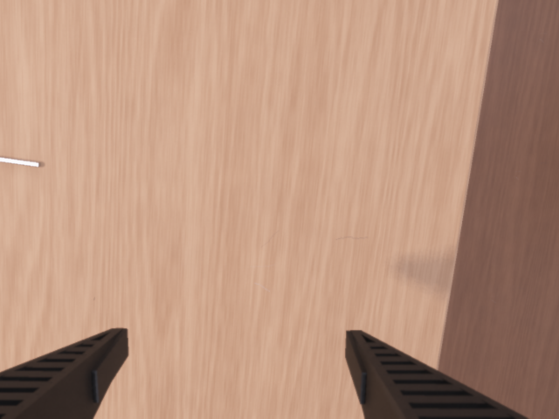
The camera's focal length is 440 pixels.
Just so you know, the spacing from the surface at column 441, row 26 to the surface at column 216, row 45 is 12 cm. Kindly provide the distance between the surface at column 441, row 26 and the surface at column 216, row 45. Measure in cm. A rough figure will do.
12

